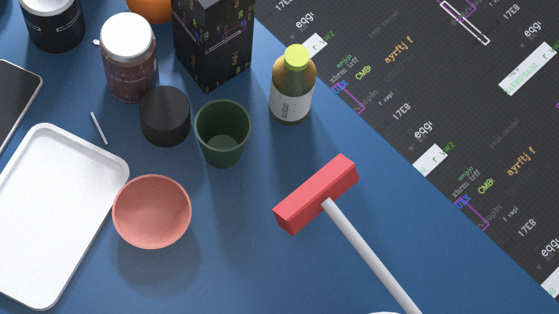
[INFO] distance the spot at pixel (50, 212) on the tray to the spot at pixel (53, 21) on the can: 0.8 ft.
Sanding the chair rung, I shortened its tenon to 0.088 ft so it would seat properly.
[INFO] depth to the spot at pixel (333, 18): 8.3 ft.
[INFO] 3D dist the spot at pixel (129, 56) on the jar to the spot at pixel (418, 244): 1.4 ft.
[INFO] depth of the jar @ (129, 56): 4.4 ft.
